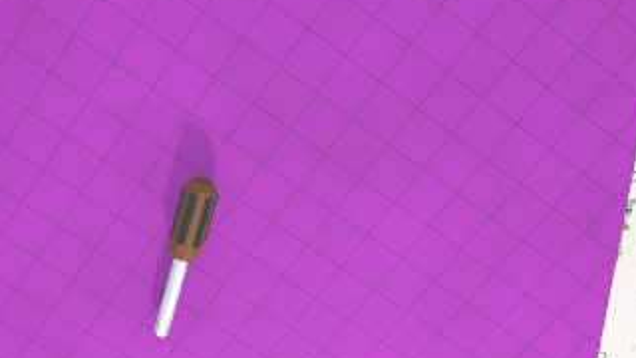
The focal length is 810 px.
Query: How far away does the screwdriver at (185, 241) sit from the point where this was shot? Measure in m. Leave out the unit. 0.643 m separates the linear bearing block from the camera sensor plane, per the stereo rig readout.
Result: 0.385
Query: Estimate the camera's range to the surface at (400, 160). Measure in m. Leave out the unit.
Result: 0.398
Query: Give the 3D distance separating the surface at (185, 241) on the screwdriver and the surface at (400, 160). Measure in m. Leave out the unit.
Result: 0.111
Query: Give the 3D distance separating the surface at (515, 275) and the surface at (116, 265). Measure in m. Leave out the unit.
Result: 0.204
